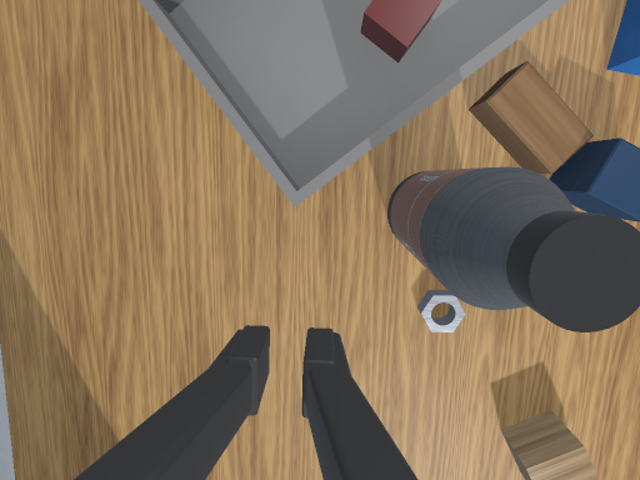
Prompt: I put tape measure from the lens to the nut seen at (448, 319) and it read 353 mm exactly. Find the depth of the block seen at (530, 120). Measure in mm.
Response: 291

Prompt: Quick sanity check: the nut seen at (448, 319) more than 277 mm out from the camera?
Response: yes

